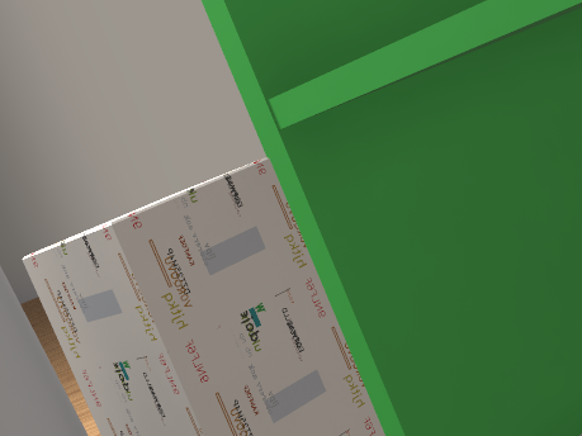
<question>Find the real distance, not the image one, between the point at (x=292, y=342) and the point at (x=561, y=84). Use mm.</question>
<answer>270 mm</answer>
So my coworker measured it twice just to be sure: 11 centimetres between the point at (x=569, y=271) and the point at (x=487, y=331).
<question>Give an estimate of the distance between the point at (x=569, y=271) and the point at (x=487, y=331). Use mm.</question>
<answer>110 mm</answer>
